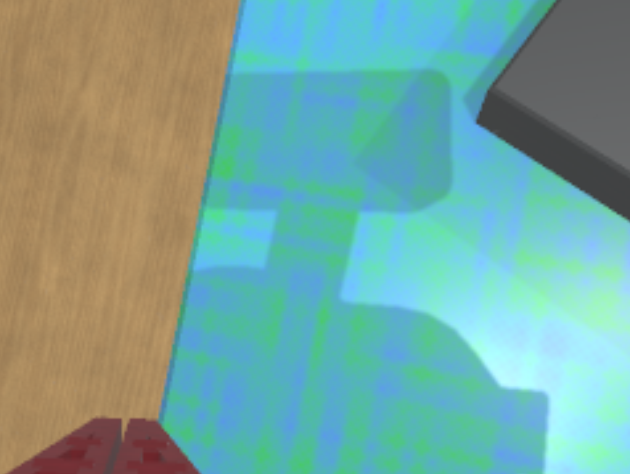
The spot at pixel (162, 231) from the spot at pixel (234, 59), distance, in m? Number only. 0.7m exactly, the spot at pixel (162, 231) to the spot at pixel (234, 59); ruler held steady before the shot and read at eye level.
0.7
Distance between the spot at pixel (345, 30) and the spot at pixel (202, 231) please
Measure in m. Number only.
0.044
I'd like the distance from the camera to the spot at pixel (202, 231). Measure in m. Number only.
0.133
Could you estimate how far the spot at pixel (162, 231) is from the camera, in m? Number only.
0.817
